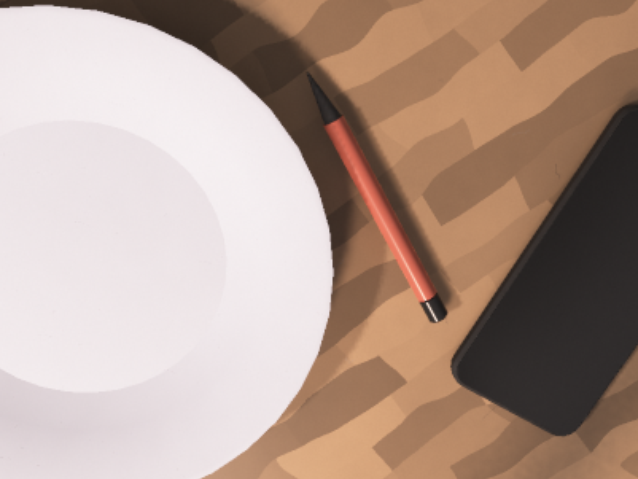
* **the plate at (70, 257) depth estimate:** 388 mm
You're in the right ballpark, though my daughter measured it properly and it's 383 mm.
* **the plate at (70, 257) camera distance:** 383 mm
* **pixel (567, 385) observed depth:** 405 mm
